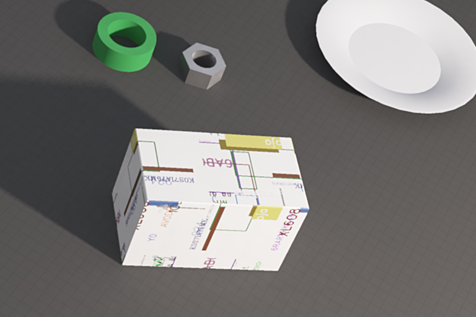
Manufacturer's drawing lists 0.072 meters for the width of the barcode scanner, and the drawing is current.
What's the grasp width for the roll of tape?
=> about 0.048 meters
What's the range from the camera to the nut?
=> about 1.206 meters
